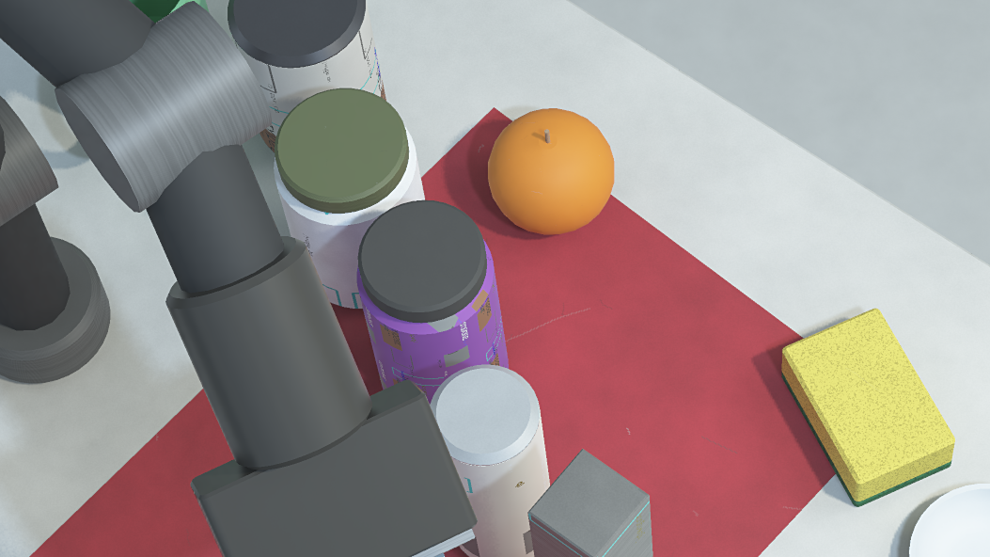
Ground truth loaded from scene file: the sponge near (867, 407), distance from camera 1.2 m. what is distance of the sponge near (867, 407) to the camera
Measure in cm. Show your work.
Depth: about 120.0 cm (as stated)
There's nothing to calculate: the depth is 120.0 cm.
